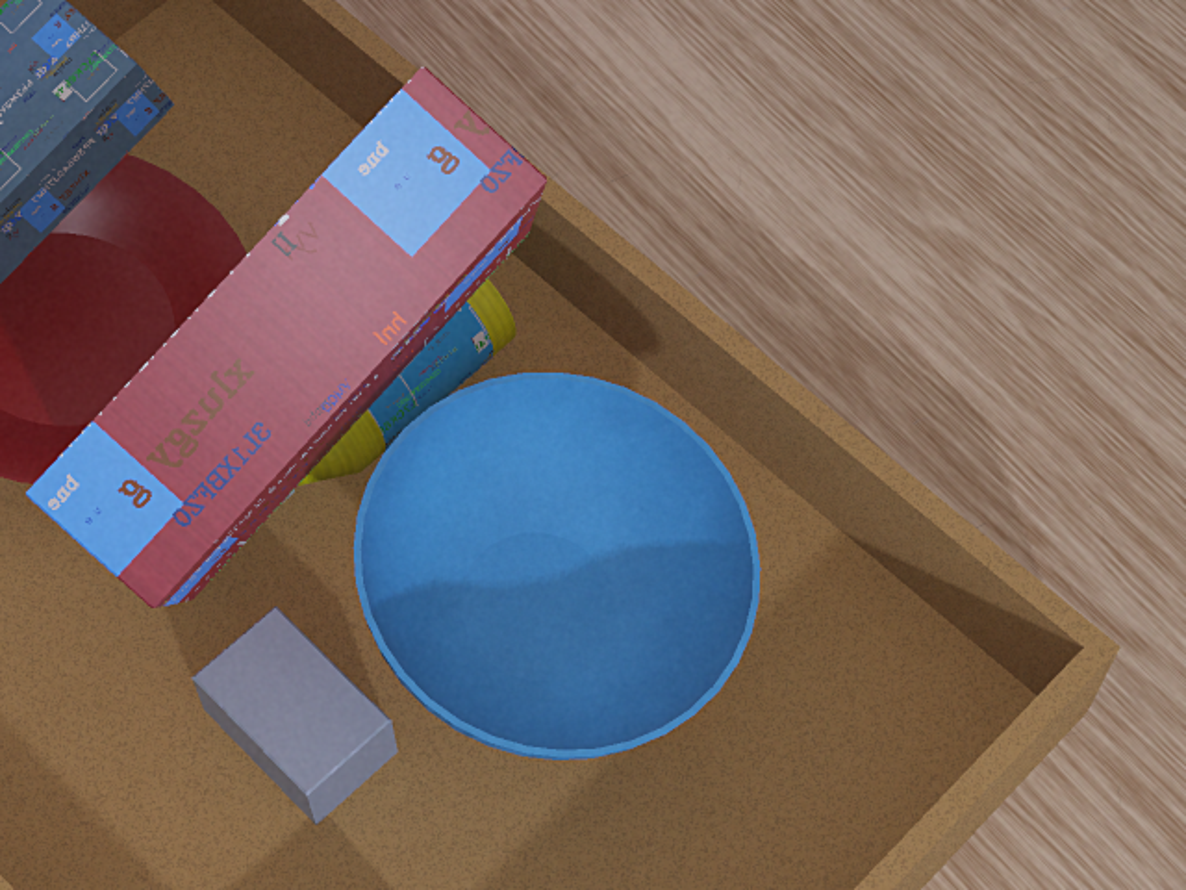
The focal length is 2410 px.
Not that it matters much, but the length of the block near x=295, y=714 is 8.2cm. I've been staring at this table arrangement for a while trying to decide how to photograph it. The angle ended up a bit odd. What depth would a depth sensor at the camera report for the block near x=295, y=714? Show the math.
Physical span ≈ 8.2 cm (from the question)
Edges: (229, 645), (362, 782)
Span in pixels = √((362 − 229)² + (782 − 645)²) = 191 px
Depth = focal length × physical span / span in pixels = 2410 × 8.2 / 191 = 103.5 cm
